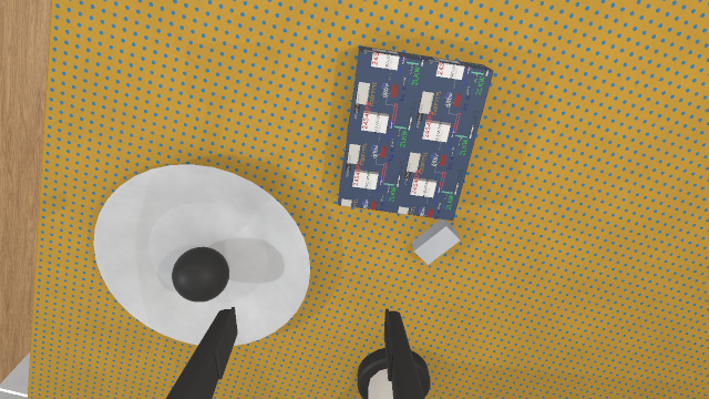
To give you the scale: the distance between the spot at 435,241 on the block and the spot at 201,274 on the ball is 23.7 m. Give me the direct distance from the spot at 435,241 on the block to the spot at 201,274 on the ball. 23.7 m can't be right. It looks like about 23.7 cm.
